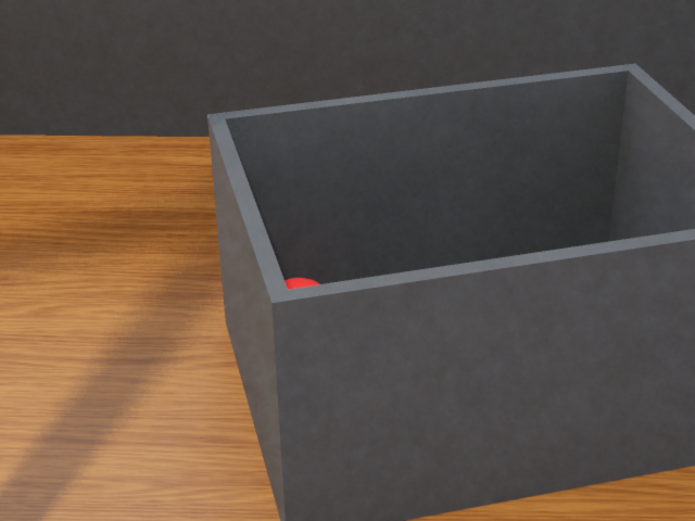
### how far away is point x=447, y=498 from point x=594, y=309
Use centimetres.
Just about 19 cm.

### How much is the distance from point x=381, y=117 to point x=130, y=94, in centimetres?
My estimate is 66.1 cm.

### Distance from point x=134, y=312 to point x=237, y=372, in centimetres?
About 14.7 cm apart.

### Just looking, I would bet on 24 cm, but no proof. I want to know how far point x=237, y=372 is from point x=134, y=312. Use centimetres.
About 14.7 cm.

